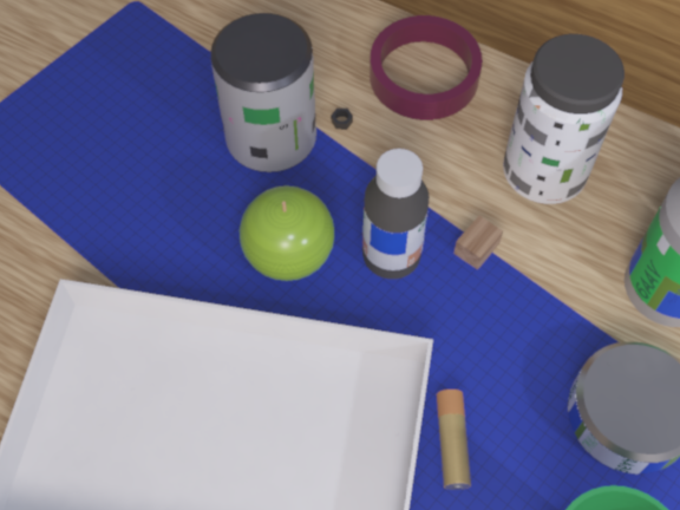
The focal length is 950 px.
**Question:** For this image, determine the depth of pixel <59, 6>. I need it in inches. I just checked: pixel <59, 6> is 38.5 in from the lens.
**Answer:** 38.5 in

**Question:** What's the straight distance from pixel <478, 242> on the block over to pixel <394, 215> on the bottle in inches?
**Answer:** 4.4 in

